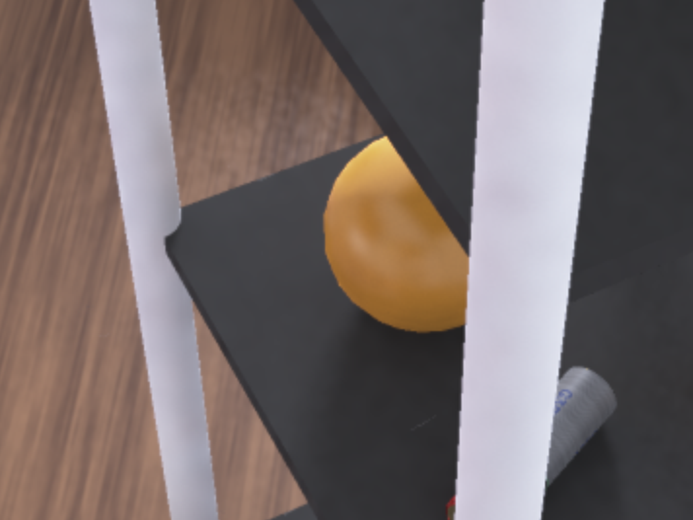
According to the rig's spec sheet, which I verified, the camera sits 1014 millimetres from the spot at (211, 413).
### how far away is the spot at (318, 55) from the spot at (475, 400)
749 millimetres.

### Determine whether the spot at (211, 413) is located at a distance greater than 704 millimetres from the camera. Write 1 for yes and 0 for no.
1

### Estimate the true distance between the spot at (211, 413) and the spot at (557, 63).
678 millimetres.

